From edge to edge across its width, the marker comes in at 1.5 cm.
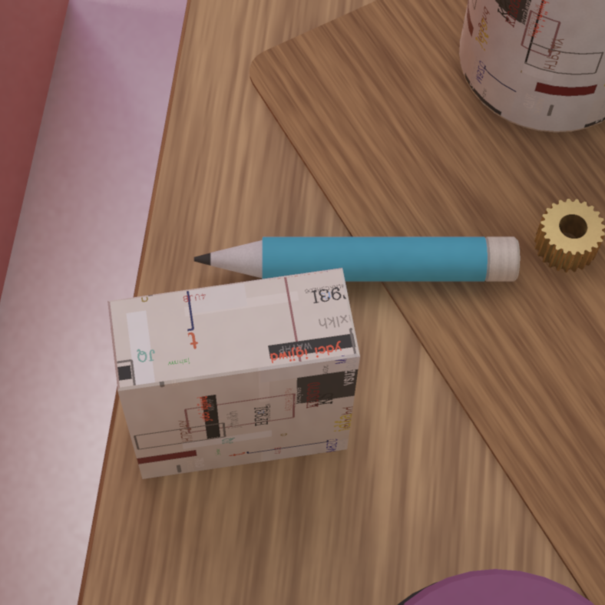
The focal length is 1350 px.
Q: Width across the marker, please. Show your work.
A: Actual size ≈ 1.5 cm, as given
Answer: 1.5 cm
